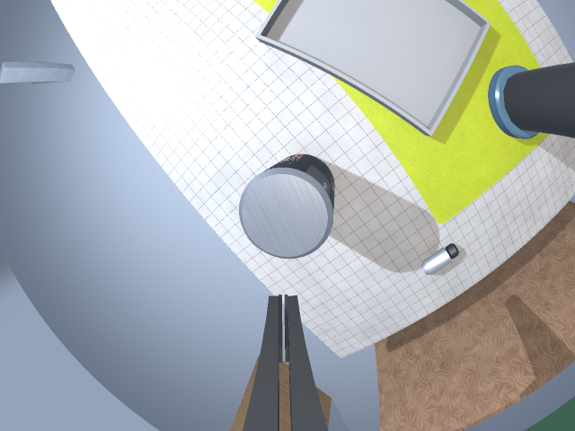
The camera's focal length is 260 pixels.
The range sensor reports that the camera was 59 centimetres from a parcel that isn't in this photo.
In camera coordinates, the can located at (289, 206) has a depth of 18.7 centimetres.
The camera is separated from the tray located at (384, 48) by 22.1 centimetres.
